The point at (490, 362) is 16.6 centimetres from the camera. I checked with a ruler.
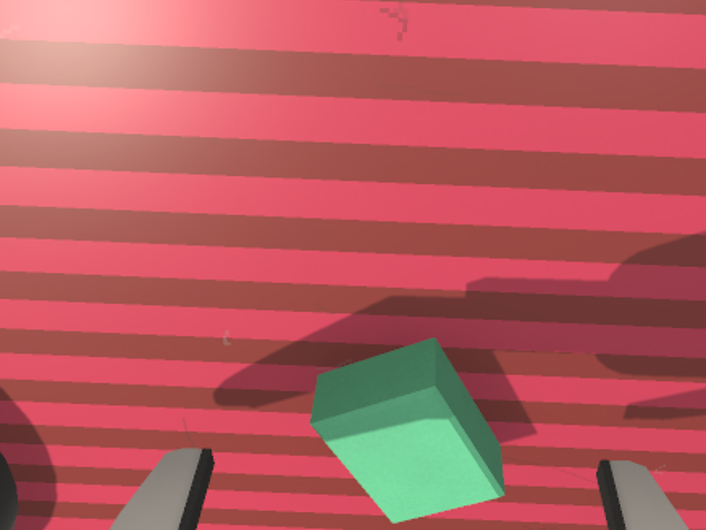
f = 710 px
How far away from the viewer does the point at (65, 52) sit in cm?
12.8 centimetres.
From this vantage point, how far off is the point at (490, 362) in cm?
The depth is 16.6 centimetres.
